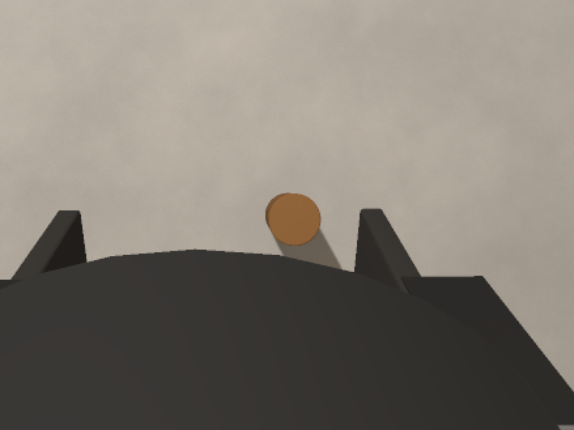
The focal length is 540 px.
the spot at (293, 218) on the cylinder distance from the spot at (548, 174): 14.8 centimetres
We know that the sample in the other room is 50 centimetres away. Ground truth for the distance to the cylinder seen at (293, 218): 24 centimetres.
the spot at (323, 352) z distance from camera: 3.6 centimetres
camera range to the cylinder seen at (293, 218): 24 centimetres
